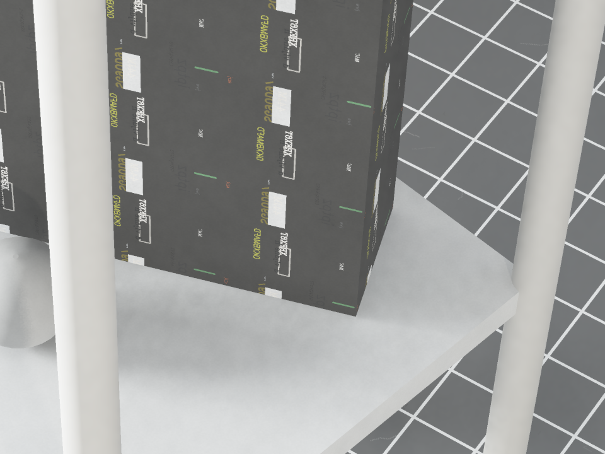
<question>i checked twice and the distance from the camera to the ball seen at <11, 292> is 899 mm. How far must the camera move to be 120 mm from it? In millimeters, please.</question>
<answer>779 mm</answer>
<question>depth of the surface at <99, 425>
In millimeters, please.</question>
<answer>741 mm</answer>
